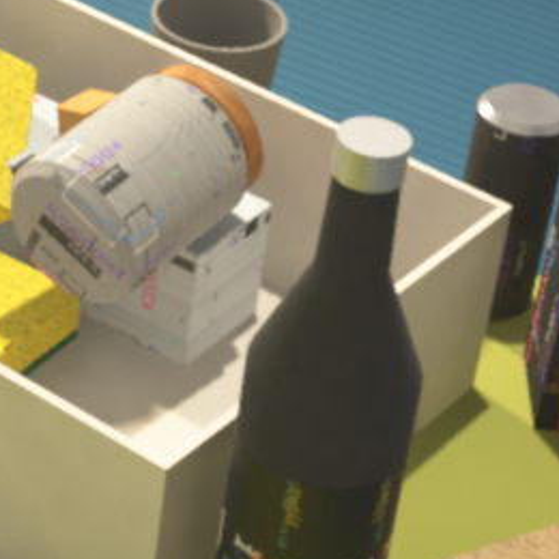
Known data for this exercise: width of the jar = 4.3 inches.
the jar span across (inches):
4.3
